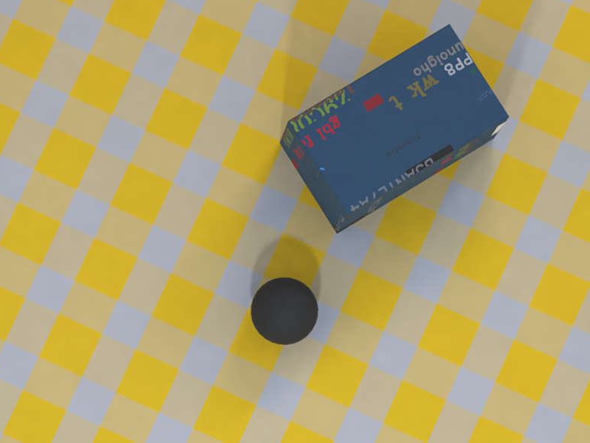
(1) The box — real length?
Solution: approximately 0.4 feet
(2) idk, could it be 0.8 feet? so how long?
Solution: approximately 0.4 feet
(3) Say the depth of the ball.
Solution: approximately 7.2 feet
